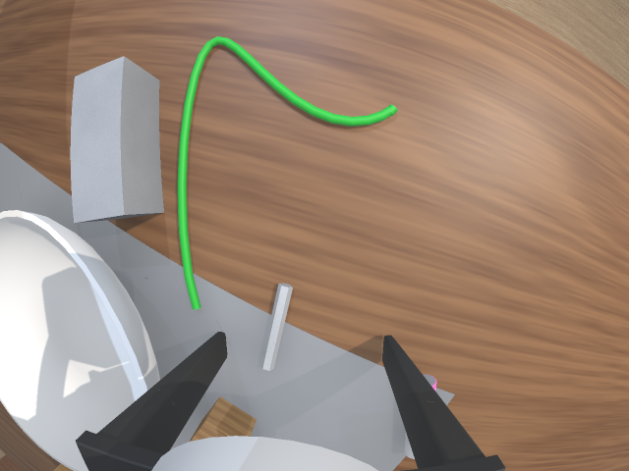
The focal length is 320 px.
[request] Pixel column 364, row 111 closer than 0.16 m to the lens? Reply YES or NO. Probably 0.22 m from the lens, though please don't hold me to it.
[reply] YES
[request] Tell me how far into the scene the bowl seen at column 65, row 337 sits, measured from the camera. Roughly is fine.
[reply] About 0.15 m.
